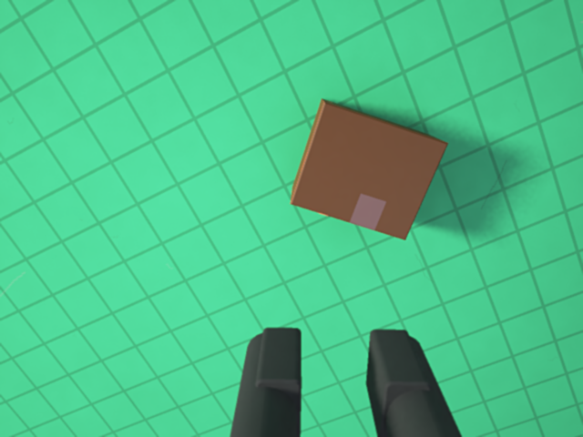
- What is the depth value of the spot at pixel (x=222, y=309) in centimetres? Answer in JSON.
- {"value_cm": 28}
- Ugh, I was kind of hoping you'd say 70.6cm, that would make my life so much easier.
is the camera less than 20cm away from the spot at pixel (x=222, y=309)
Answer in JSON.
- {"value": false}
